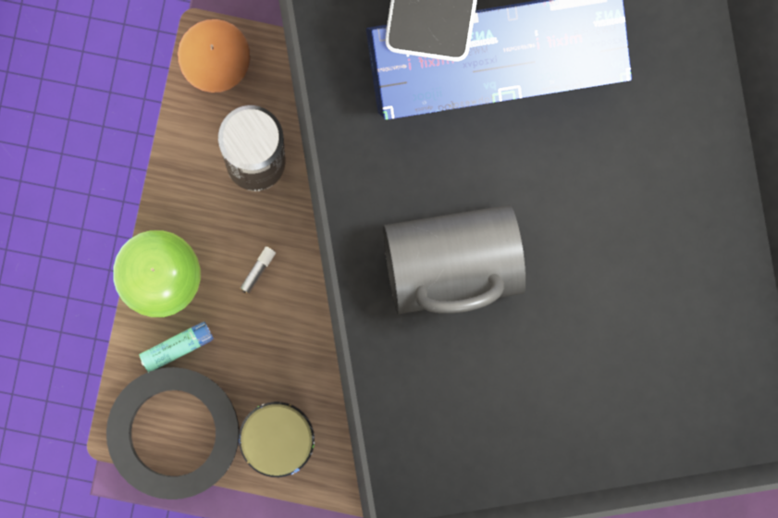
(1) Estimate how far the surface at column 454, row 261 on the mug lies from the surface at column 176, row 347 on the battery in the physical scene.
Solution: A string stretched from the surface at column 176, row 347 on the battery to the surface at column 454, row 261 on the mug would measure 0.8 ft.
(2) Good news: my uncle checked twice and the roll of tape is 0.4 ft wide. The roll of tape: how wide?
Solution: The roll of tape has a width of 0.4 ft.
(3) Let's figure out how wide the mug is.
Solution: For the mug, the width is 0.4 ft.
